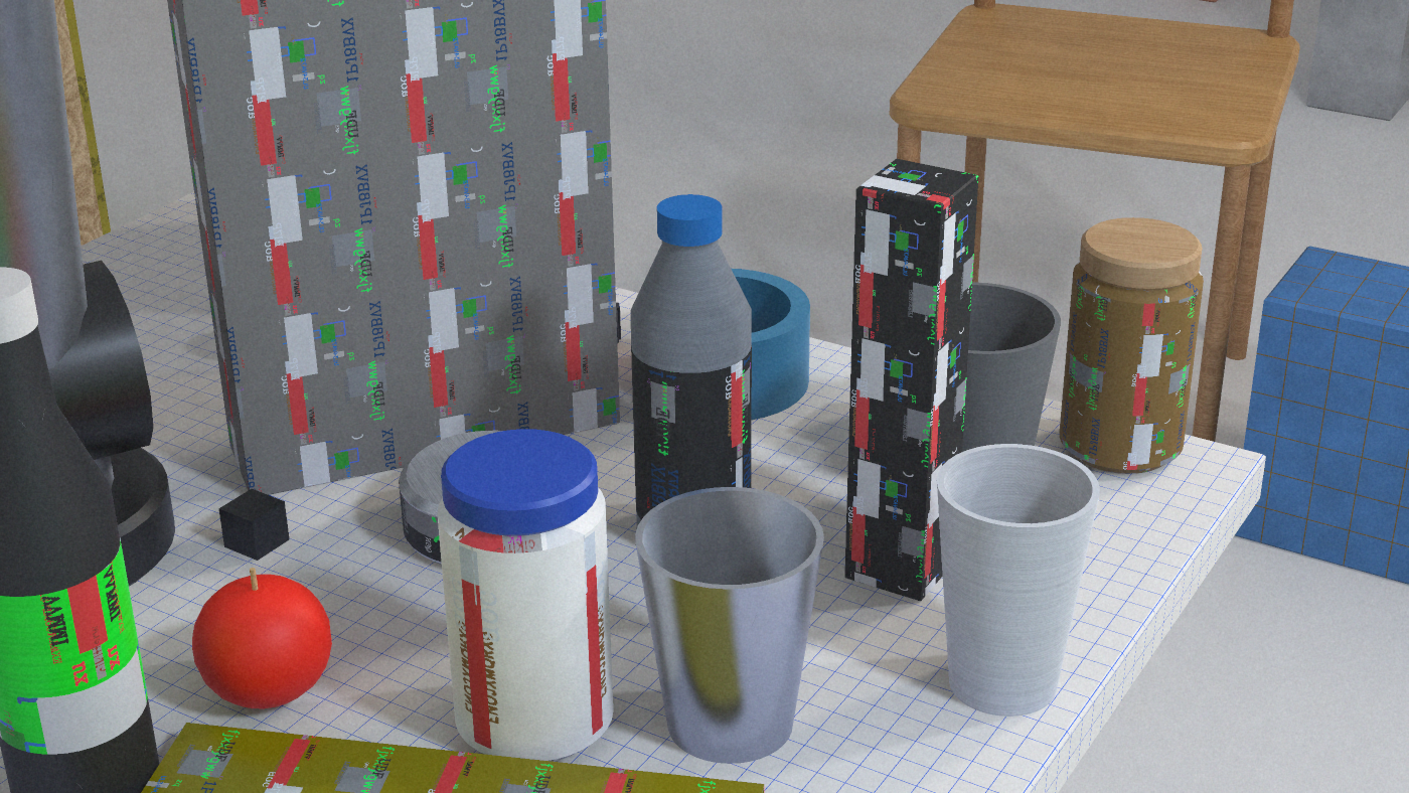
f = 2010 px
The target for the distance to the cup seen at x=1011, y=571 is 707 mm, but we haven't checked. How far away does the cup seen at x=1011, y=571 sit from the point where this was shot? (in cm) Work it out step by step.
Actual size ≈ 11.7 cm
Endpoints: (1018, 444), (1018, 715)
Apparent size = 715 - 444 = 271 px
Distance = focal length * actual size / apparent size = 2010 * 11.7 / 271 = 86.8 cm
